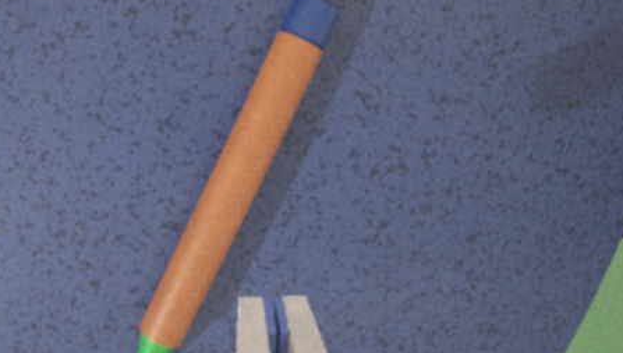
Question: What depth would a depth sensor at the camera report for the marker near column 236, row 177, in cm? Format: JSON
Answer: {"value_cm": 17}

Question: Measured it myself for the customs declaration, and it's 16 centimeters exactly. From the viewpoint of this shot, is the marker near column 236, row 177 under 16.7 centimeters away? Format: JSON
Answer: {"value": true}

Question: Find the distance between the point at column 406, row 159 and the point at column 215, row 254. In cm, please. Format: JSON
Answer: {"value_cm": 7.1}

